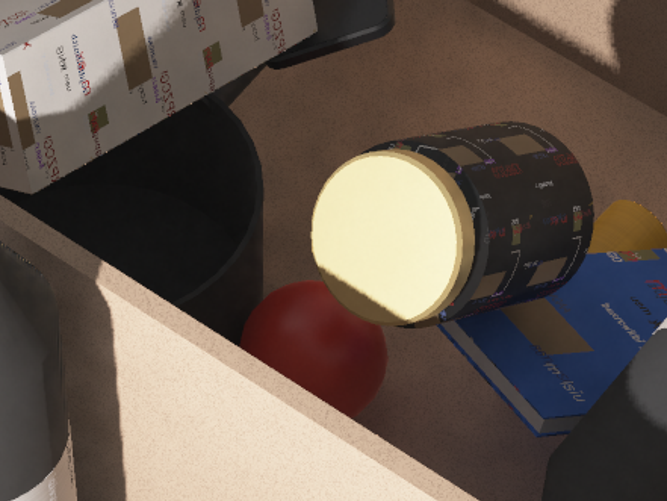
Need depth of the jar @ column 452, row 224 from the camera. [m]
1.88 metres

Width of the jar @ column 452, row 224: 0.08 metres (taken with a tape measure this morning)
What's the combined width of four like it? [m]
0.32 metres

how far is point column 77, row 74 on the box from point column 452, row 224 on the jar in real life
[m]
0.2 metres

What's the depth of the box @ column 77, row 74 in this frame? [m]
1.91 metres

